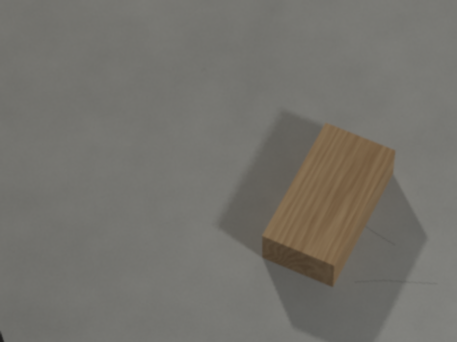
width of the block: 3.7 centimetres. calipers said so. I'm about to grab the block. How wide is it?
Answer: 3.7 centimetres
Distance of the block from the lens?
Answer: roughly 81.9 centimetres
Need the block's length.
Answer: roughly 6.8 centimetres
